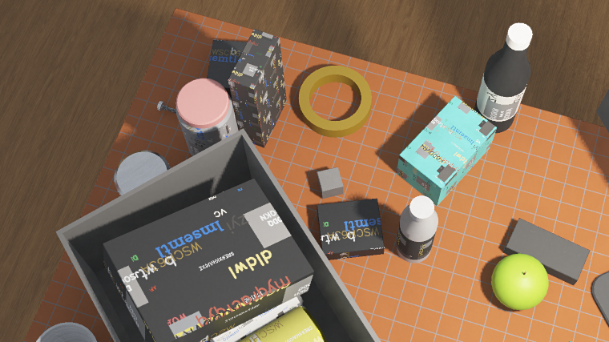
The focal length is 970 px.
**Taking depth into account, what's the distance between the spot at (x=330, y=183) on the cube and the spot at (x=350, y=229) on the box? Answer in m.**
0.07 metres

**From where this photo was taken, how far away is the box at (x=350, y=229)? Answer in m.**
1.32 metres

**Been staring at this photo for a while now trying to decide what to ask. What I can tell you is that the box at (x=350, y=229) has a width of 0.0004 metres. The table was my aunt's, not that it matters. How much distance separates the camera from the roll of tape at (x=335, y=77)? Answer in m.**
1.43 metres

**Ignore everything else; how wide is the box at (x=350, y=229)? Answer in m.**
Roughly 0.08 metres. The 0.0004 metres figure must have the wrong number or unit.

